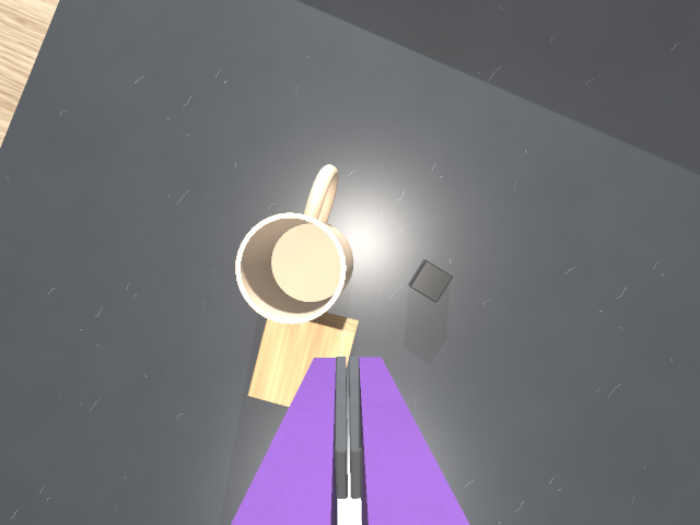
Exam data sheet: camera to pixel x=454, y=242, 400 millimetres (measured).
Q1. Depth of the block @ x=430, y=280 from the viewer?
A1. Approx. 380 millimetres.

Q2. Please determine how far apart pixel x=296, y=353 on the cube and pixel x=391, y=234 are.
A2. Approx. 117 millimetres.

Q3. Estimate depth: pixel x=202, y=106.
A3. Approx. 406 millimetres.

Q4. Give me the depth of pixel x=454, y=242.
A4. 400 millimetres.

